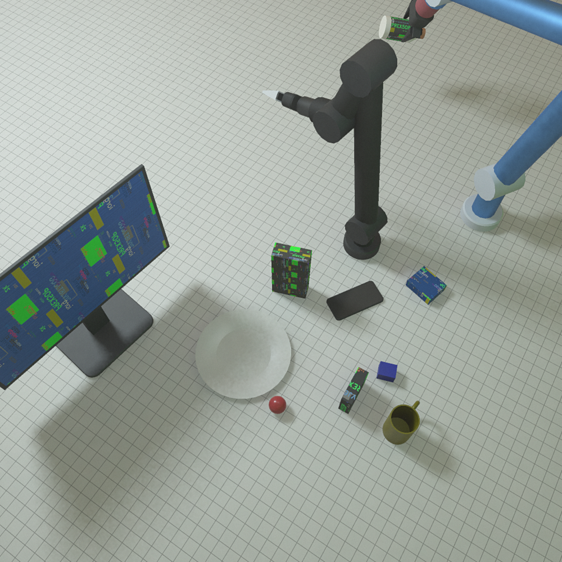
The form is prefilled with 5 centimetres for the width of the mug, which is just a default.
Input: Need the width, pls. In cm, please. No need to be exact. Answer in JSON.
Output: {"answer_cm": 7}
